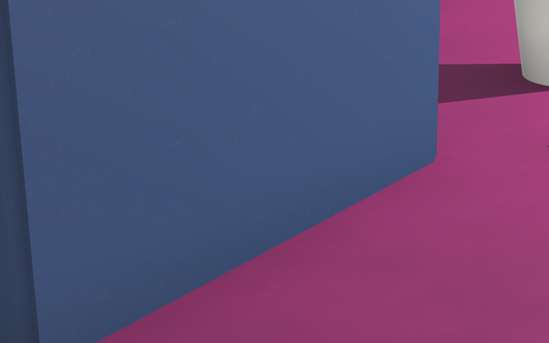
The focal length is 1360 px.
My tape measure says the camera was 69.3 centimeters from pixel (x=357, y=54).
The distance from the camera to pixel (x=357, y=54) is 69.3 centimeters.
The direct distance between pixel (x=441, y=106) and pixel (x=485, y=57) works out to 11.8 centimeters.
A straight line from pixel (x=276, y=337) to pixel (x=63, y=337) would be 9 centimeters long.
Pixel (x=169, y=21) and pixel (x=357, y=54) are 14.6 centimeters apart.
